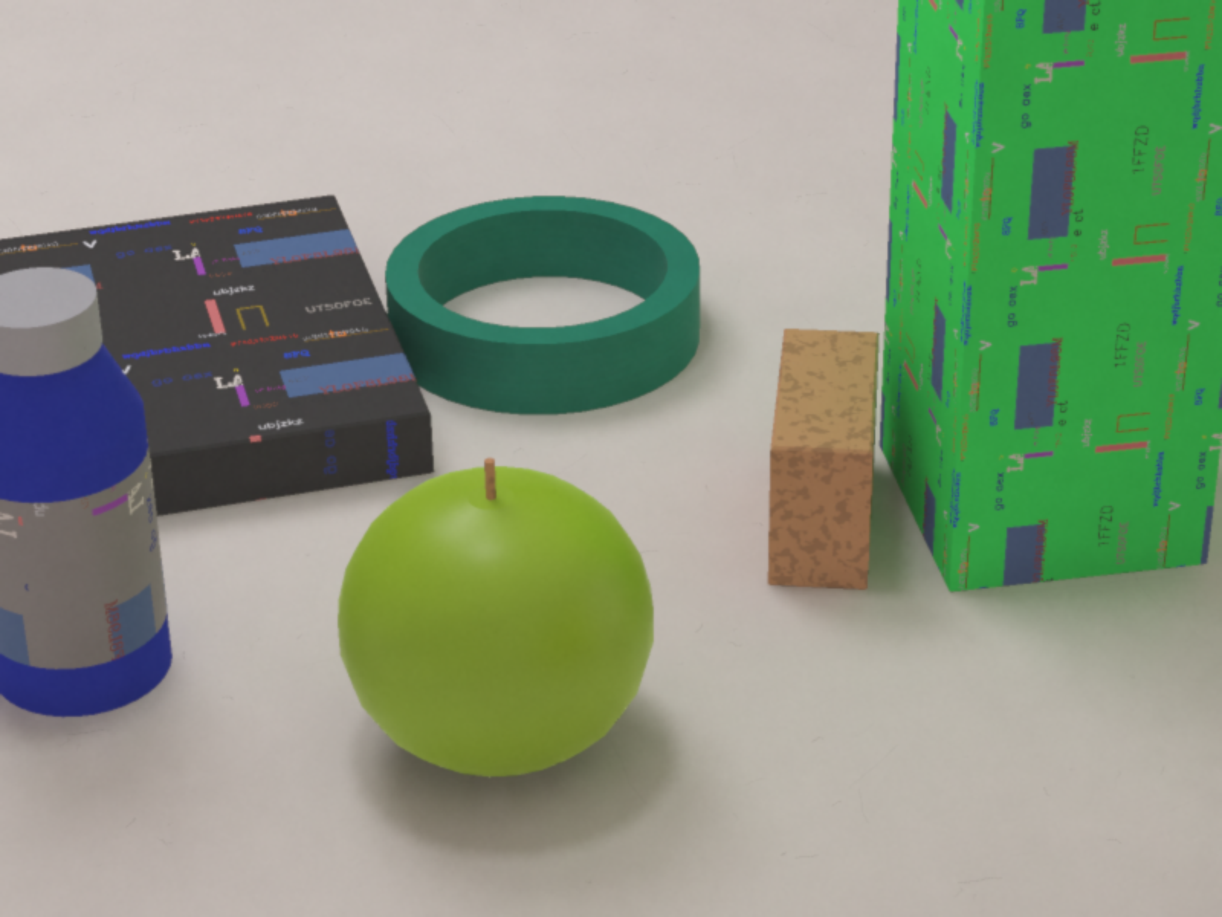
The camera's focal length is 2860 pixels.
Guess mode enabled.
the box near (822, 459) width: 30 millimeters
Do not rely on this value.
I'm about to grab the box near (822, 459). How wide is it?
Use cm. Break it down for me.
Depth ≈ 74.1 cm
Edges: (770, 456), (872, 461)
Span in pixels = √((872 - 770)² + (461 - 456)²) = 102 px
Actual span = depth × span in pixels / focal length = 74.1 × 102 / 2860 = 2.6 cm
